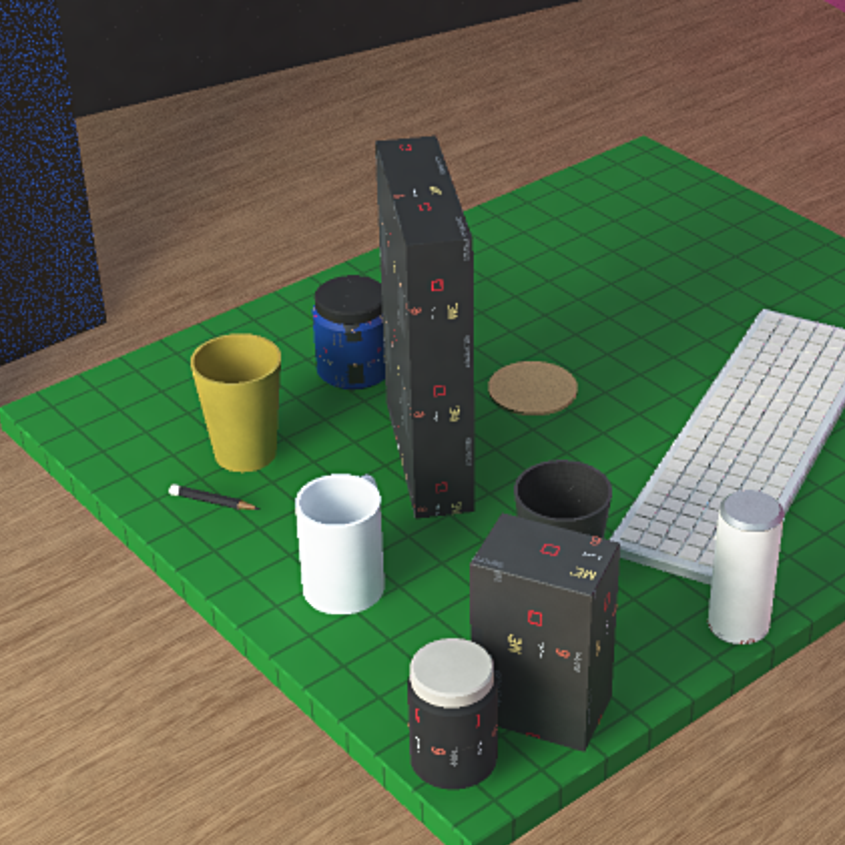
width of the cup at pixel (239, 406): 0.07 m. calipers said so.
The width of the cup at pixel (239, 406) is 0.07 m.
